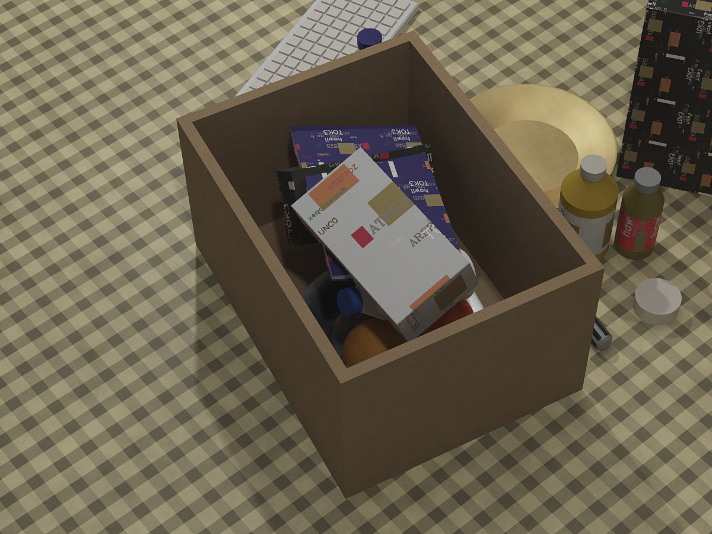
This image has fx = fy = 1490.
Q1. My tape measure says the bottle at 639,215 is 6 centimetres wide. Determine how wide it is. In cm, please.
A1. 6 cm.

